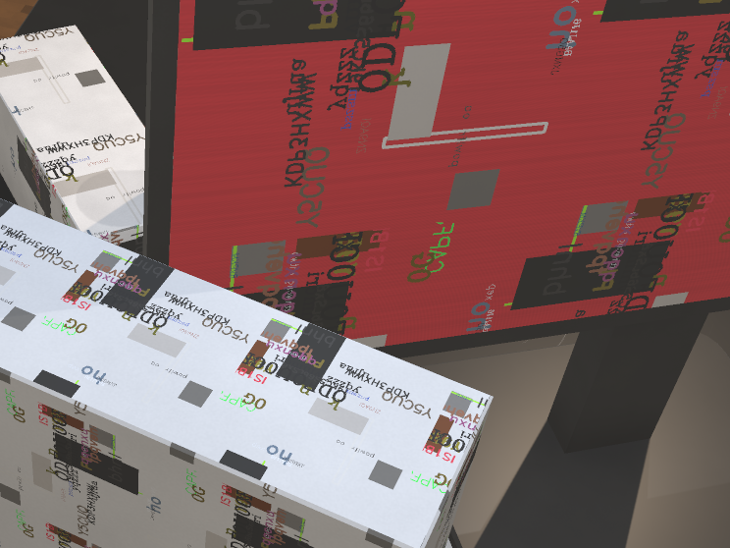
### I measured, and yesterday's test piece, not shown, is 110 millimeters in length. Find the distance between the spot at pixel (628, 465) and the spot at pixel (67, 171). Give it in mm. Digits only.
365

